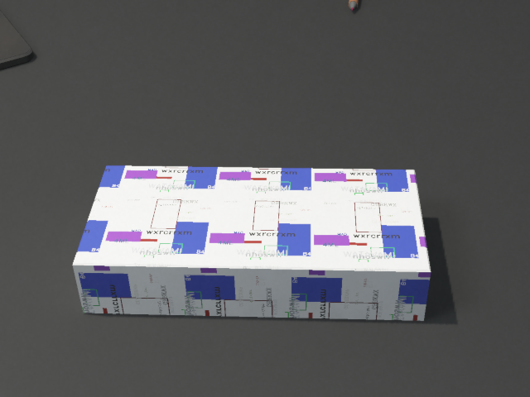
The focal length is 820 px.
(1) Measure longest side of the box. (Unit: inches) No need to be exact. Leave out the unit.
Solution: 7
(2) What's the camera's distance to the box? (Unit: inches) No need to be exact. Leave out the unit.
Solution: 17
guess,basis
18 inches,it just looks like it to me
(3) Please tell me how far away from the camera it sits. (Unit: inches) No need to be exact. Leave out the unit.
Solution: 17
